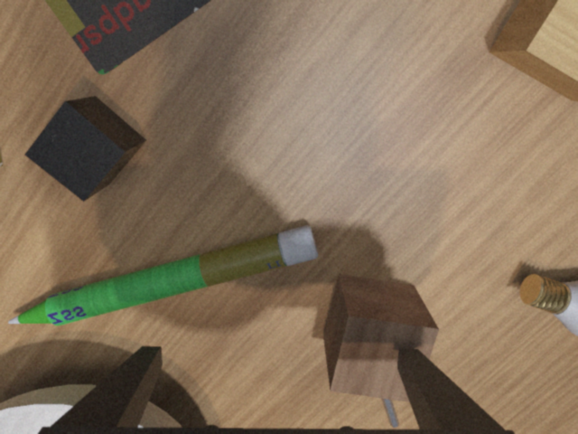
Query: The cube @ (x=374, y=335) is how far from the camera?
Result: About 6.7 inches from the camera.
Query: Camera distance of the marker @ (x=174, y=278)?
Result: About 7.3 inches from the camera.
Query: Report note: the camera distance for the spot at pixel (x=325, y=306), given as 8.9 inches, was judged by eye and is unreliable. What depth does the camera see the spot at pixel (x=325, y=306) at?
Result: Estimated at 8.1 inches.
